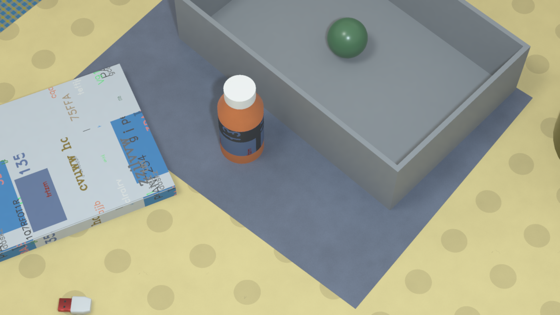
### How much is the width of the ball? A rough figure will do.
Approx. 0.04 metres.

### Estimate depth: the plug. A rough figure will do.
Approx. 0.97 metres.

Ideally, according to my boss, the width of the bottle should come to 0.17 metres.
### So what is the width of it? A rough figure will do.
Approx. 0.04 metres.

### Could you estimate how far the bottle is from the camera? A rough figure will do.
Approx. 0.99 metres.

